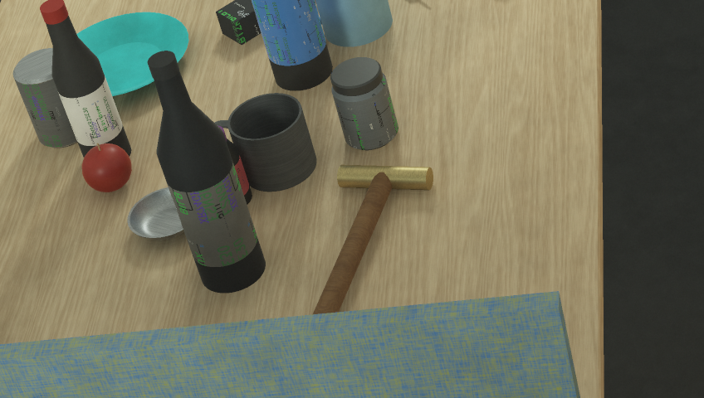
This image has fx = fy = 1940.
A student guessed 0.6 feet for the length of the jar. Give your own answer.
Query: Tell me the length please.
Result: 0.4 feet
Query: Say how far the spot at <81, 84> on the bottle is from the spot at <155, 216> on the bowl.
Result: 0.6 feet
